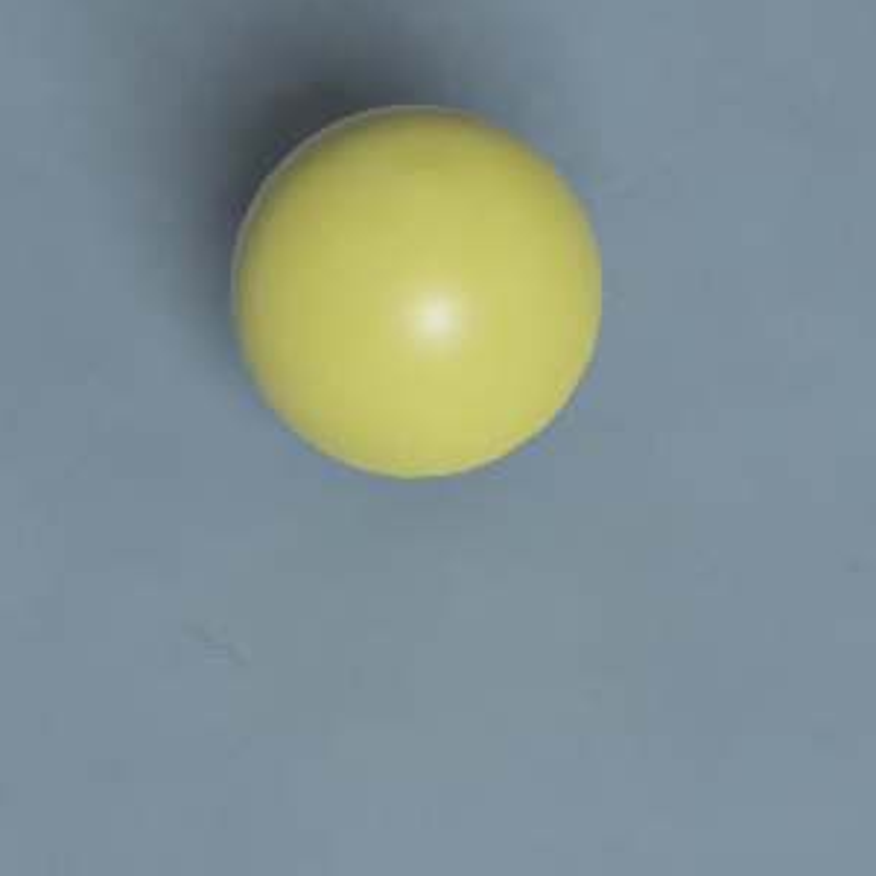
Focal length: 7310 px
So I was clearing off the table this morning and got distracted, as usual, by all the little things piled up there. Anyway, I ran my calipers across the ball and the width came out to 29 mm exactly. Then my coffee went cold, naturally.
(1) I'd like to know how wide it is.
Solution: You said it's 29 mm.
